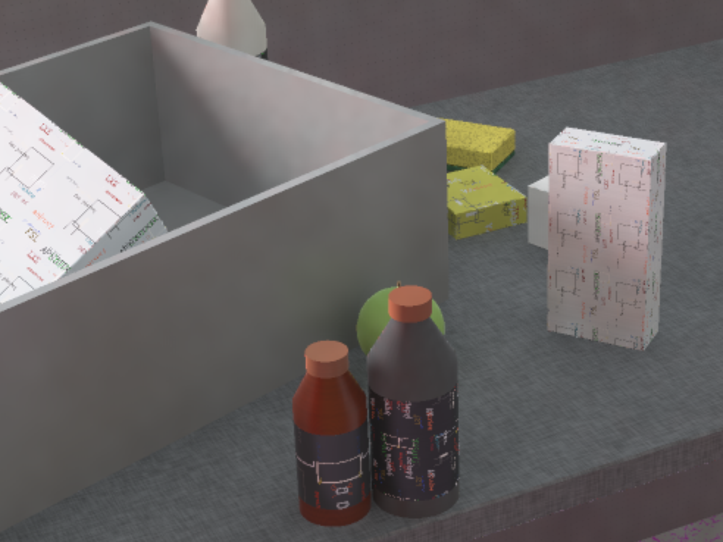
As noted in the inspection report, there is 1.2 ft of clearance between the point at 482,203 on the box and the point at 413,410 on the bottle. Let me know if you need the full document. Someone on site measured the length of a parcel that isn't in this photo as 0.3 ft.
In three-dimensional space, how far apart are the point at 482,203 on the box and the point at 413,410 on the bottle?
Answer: 1.2 ft
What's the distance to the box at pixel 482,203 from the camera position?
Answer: 4.1 ft
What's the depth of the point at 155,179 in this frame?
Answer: 4.5 ft
